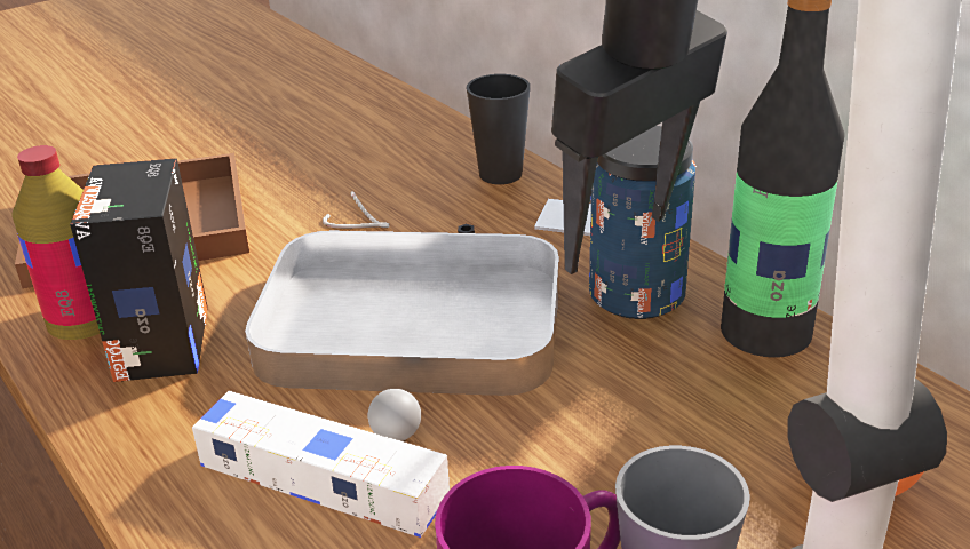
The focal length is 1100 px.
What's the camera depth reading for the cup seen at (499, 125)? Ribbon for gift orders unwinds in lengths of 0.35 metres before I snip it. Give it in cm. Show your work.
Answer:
True span ≈ 11.4 cm
Edge pixels: (498, 74), (498, 183)
Apparent span = 183 - 74 = 109 px
Depth = focal length × true span / apparent span = 1100 × 11.4 / 109 = 115.0 cm
